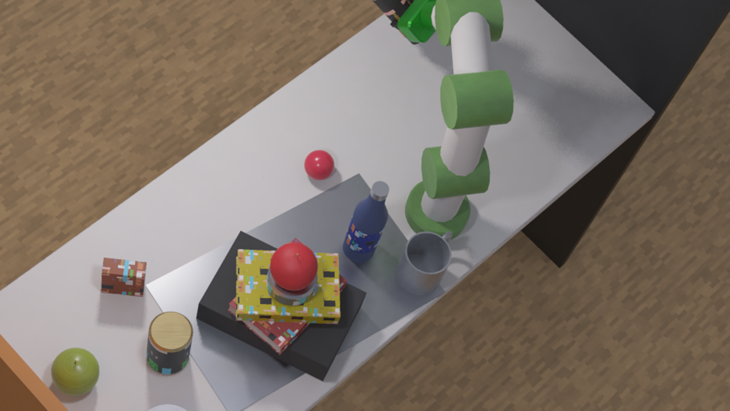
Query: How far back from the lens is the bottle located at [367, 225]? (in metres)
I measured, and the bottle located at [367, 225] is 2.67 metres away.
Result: 2.67 metres
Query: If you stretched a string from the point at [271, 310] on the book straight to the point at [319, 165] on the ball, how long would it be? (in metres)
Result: 0.35 metres
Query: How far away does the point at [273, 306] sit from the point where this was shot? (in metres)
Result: 2.59 metres
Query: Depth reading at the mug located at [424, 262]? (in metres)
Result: 2.81 metres
